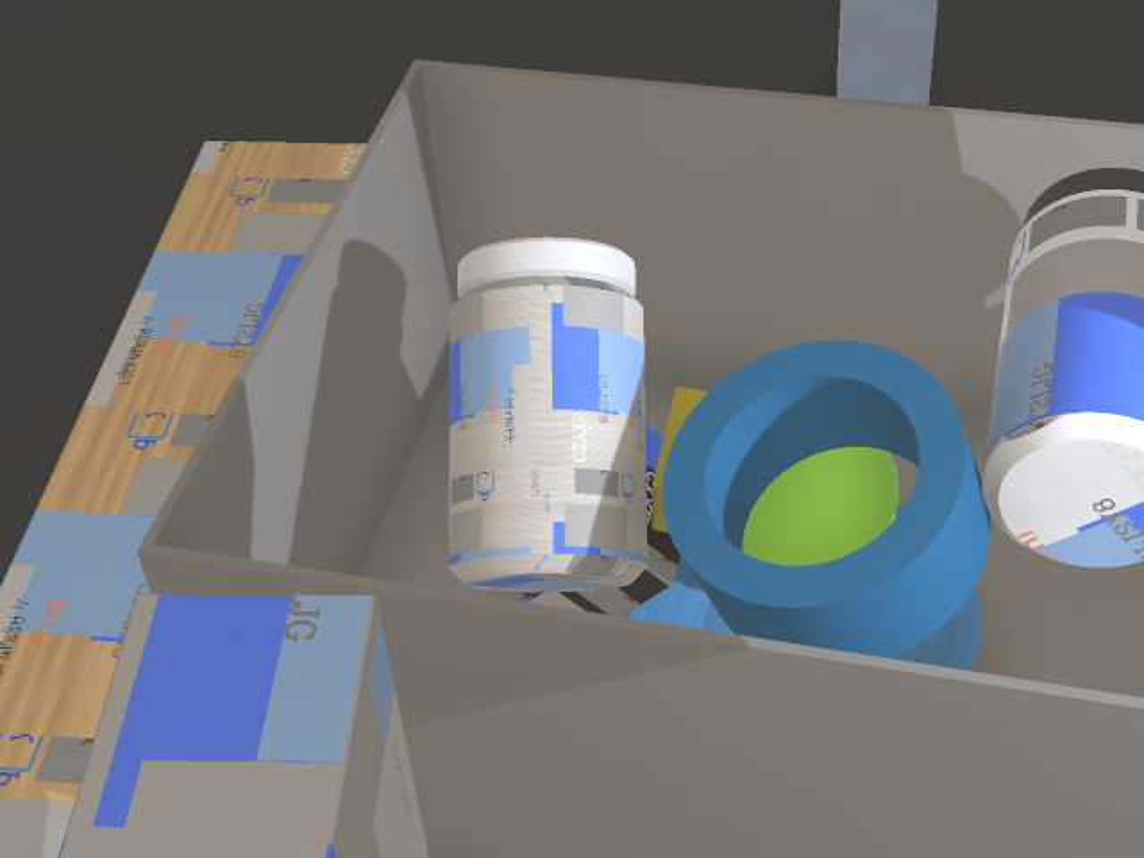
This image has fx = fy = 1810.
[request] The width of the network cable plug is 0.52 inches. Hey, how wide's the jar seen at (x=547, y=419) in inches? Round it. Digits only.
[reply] 3
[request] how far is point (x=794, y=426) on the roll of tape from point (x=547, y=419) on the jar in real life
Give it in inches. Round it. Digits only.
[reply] 4
